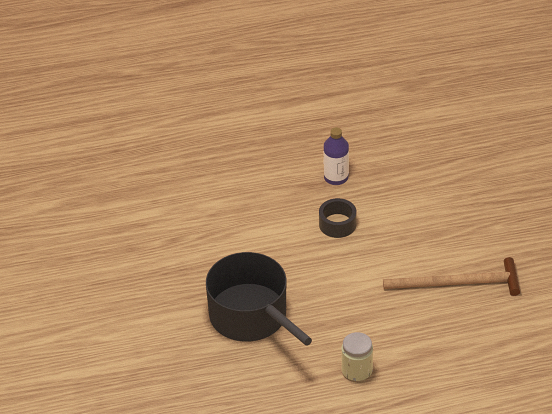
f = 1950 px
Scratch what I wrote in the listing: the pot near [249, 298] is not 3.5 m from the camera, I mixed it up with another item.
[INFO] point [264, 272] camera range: 4.9 m.
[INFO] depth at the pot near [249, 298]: 4.9 m.
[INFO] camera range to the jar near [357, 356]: 4.64 m.
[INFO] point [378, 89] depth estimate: 5.46 m.
